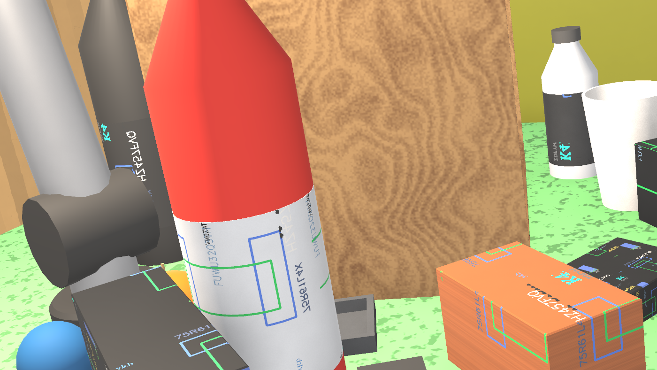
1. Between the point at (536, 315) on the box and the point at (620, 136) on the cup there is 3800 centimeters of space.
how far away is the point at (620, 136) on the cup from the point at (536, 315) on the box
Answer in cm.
Roughly 34.5 centimeters. The 3800 centimeters figure must have the wrong number or unit.
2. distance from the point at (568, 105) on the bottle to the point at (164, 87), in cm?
55 centimeters.
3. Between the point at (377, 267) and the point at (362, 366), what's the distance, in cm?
20.2 centimeters.
